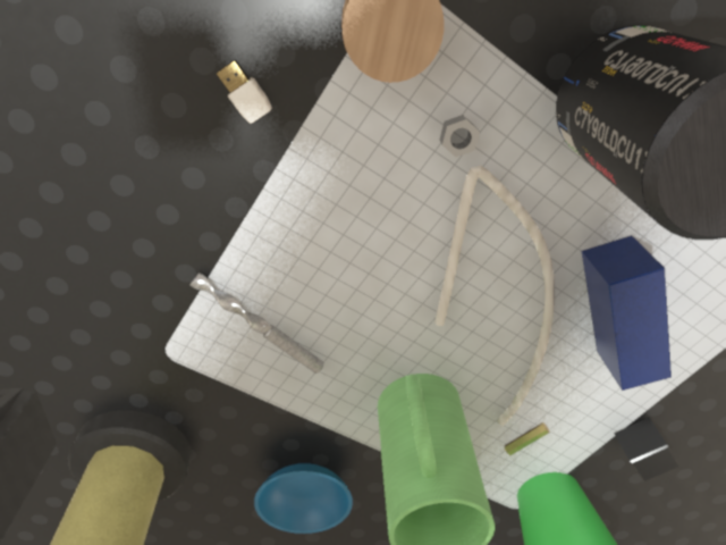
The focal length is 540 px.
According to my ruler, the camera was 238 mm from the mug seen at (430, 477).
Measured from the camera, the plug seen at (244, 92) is 210 mm away.
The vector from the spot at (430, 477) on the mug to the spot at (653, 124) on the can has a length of 166 mm.
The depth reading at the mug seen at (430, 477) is 238 mm.
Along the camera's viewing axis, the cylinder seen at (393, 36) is 183 mm out.
